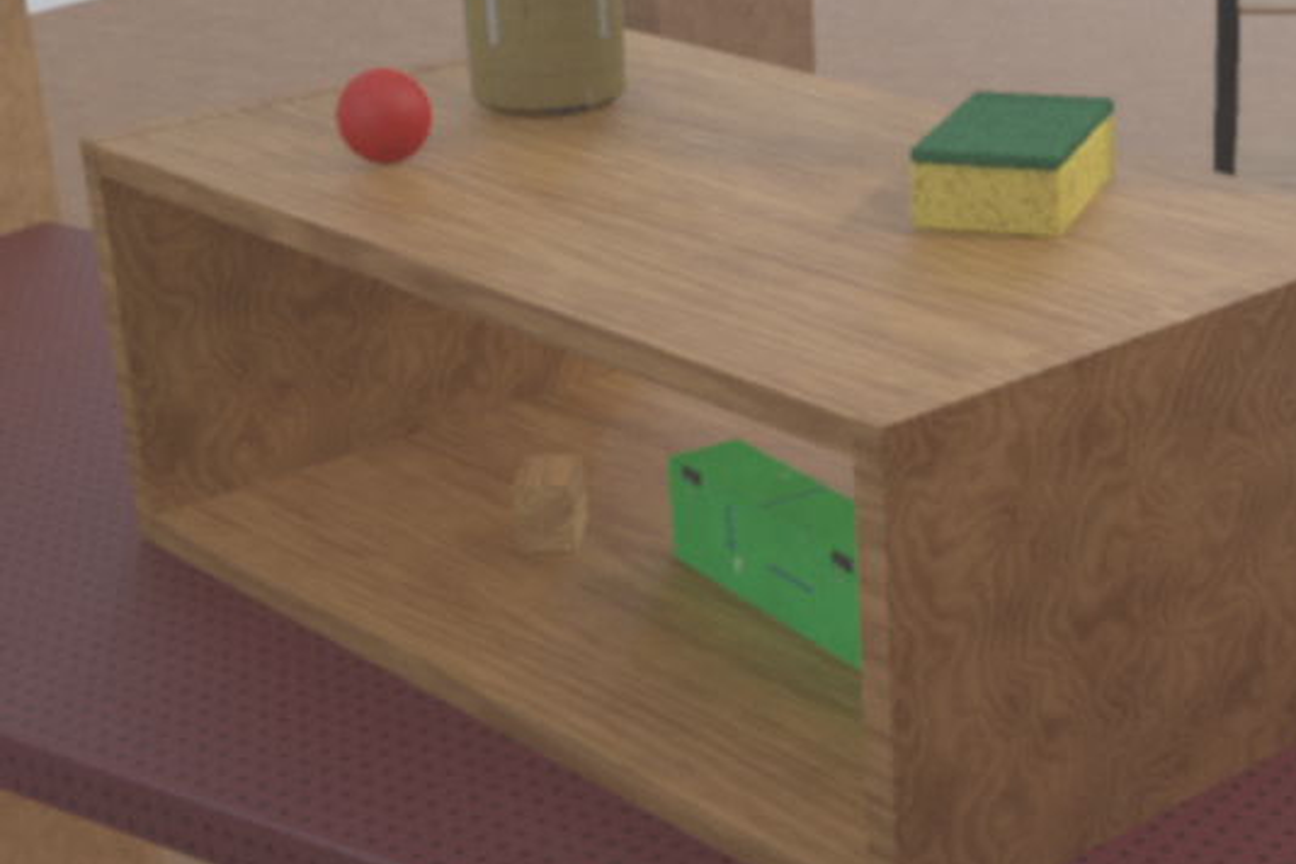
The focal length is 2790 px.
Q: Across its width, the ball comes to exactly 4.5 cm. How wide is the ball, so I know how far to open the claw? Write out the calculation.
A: Physical size: about 4.5 cm (your figure)
No estimate is needed, so the answer is 4.5 cm.
